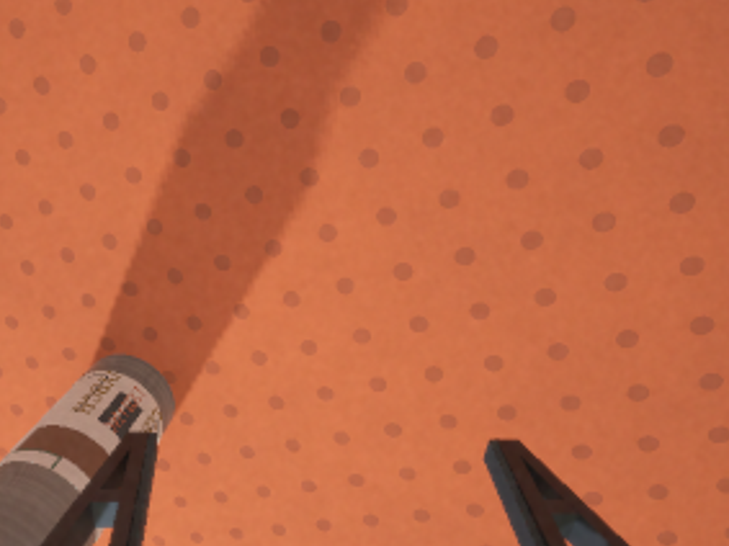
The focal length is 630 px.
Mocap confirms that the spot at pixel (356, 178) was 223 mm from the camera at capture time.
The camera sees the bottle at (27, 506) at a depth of 169 mm.
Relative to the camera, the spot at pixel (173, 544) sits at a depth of 290 mm.
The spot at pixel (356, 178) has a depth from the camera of 223 mm.
